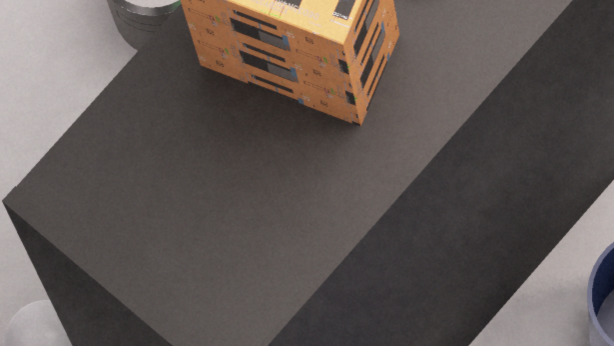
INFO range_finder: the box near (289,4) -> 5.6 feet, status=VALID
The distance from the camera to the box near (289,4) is 5.6 feet.
